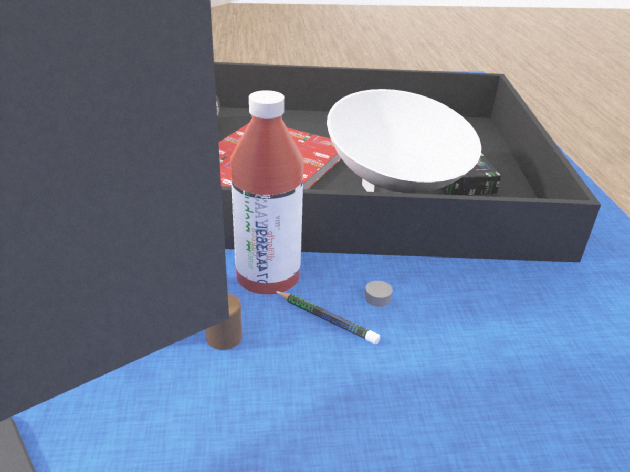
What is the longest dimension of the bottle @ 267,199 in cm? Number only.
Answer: 19.8
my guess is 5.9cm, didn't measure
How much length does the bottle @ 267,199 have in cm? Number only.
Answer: 19.8
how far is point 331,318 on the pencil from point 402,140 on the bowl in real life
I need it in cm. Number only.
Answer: 30.7
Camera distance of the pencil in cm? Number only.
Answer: 55.1
